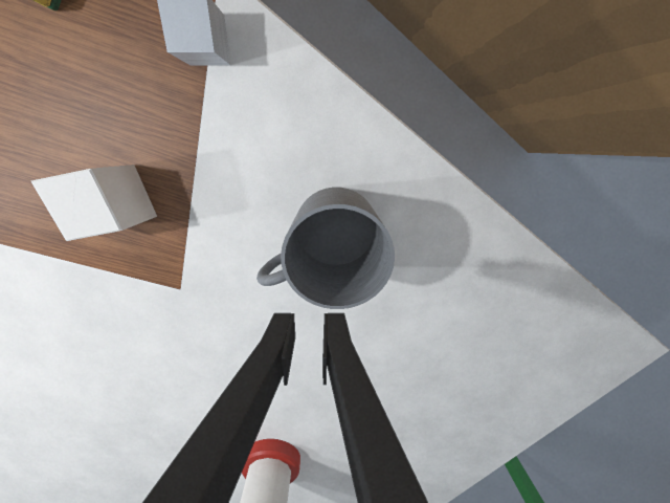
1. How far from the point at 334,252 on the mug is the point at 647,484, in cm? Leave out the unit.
252.7
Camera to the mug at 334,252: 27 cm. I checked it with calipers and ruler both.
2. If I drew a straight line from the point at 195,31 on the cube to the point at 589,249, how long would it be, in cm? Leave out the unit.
121.6
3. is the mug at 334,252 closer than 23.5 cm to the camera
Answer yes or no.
No
